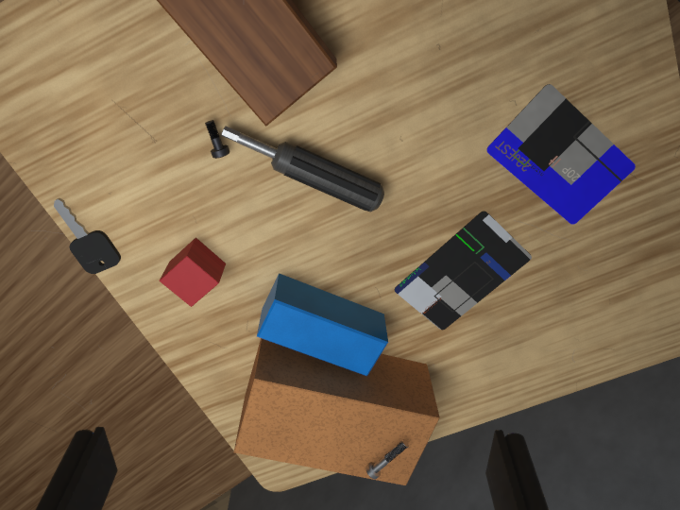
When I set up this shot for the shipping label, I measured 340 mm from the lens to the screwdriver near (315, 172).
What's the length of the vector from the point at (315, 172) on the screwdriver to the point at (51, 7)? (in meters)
0.176 m
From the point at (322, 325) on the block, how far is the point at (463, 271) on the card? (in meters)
0.109 m
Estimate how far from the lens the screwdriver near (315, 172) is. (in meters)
0.34 m
